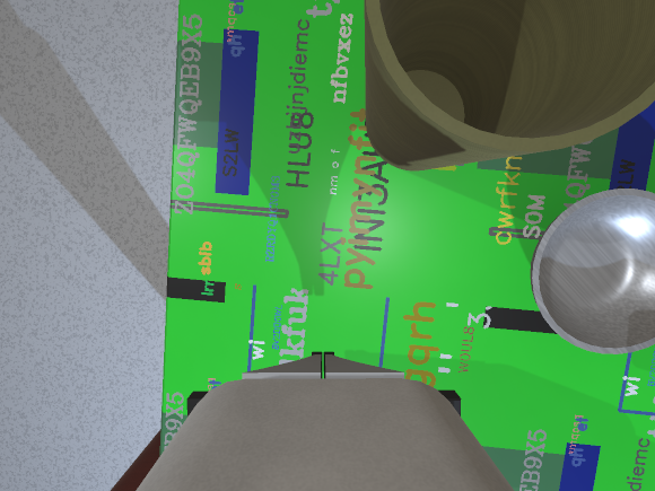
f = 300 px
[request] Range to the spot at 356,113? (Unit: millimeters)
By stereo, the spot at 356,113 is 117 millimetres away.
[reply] 117 millimetres.
